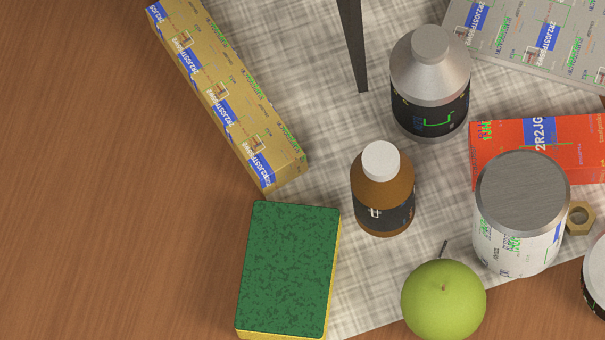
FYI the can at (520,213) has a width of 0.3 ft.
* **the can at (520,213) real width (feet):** 0.3
